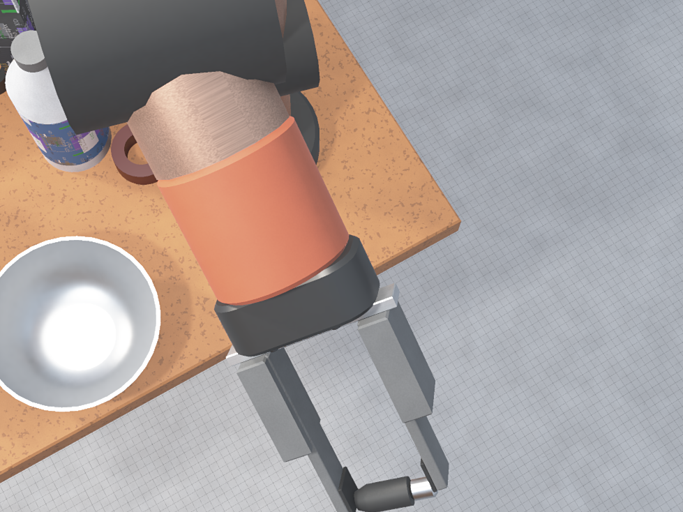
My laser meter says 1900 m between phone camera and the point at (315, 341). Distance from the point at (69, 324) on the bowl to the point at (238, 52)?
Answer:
About 544 millimeters
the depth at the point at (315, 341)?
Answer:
I think there's been a mix-up: it looks like 1935 millimeters, not 1900 m.
